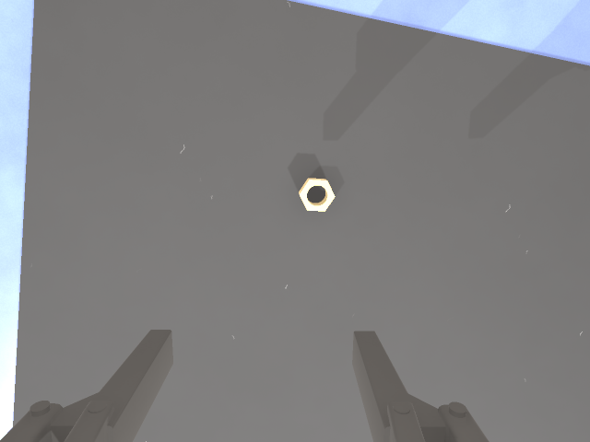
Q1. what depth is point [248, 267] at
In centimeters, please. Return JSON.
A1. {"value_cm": 26.5}

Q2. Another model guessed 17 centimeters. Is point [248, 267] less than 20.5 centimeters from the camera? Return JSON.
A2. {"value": false}

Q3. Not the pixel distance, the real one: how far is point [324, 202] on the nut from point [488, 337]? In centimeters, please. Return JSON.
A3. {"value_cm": 15.5}

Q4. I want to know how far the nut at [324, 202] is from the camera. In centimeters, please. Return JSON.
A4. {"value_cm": 24.8}

